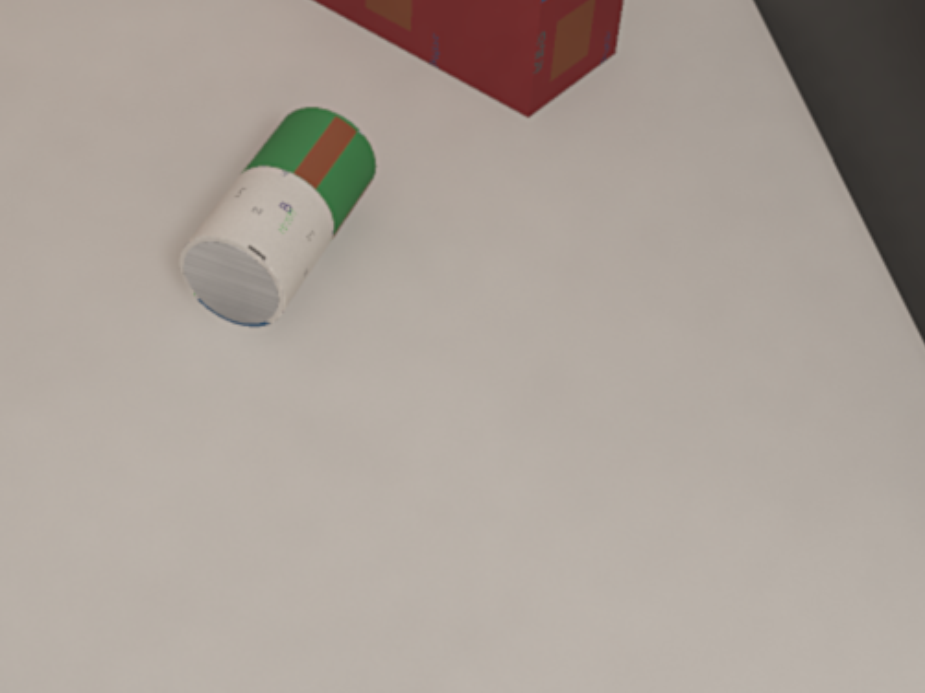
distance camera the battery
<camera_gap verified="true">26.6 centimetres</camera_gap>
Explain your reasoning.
Depth = 26.6 cm, as given
So the depth is 26.6 cm.
